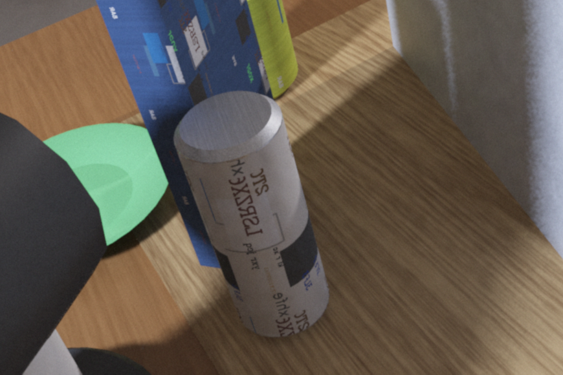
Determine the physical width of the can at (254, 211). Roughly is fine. Approximately 5 cm
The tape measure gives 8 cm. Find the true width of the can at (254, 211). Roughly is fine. 8 cm
